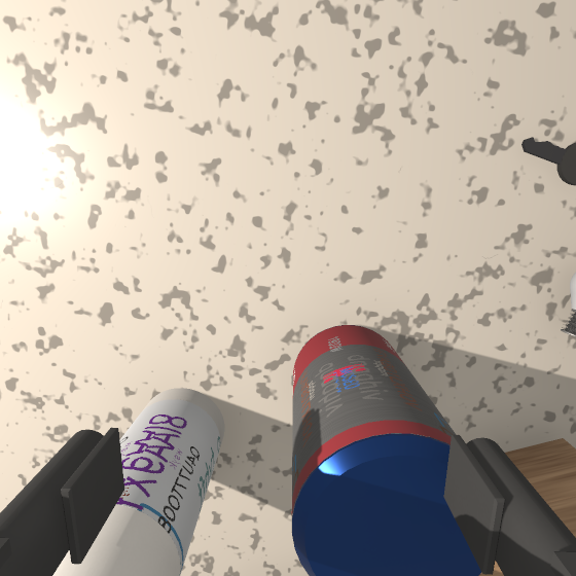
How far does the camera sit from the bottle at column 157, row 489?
The camera is 6.2 inches from the bottle at column 157, row 489.
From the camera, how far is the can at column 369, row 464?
Depth: 4.4 inches.
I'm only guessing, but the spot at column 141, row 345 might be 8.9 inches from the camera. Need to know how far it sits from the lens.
I'd say 9.2 inches.
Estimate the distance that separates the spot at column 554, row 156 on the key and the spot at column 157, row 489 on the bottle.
About 10.2 inches, straight-line.
